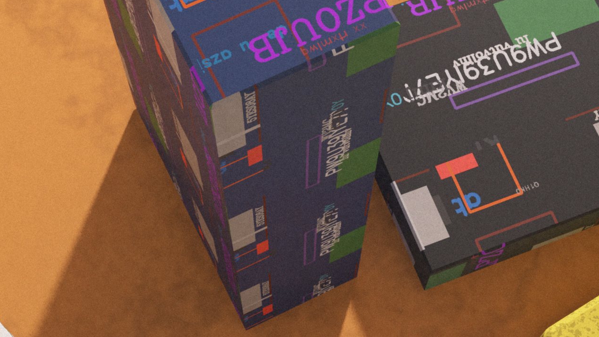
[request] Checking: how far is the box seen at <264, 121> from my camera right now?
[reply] ~9.5 inches.
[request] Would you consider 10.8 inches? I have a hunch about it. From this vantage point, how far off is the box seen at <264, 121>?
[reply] ~9.5 inches.
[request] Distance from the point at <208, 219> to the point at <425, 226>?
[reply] ~3 inches.
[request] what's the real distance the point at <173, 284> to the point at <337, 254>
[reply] ~2.5 inches.
